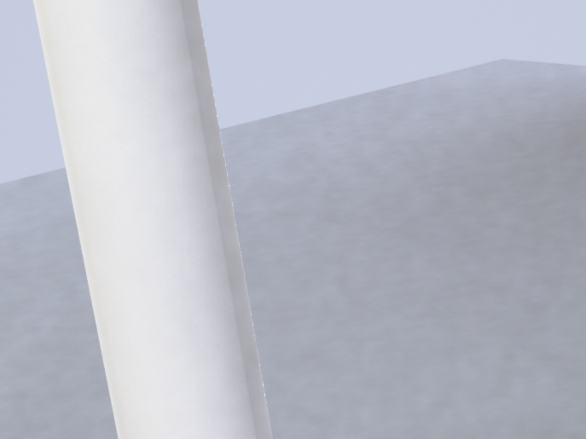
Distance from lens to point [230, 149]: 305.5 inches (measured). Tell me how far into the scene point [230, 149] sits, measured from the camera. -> 305.5 inches, as you mentioned.
